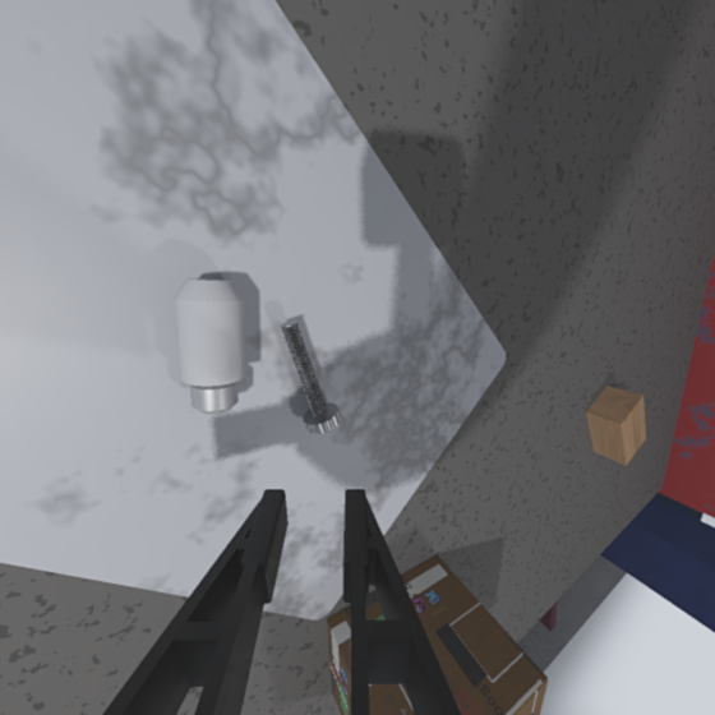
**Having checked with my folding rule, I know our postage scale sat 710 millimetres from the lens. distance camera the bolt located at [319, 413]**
Its depth is about 155 millimetres.

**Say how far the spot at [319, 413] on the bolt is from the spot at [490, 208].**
Straight line: 162 millimetres.

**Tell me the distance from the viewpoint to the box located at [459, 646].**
The camera is 196 millimetres from the box located at [459, 646].

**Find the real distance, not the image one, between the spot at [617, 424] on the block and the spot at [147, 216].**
Approximately 399 millimetres.

